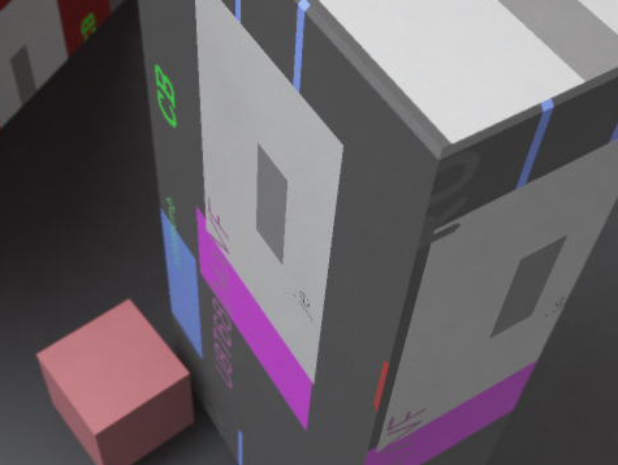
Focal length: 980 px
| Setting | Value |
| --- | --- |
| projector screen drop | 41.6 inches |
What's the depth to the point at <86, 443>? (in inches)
10.6
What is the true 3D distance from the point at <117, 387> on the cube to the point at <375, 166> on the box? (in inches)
6
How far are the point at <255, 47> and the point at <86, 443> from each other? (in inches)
6.3
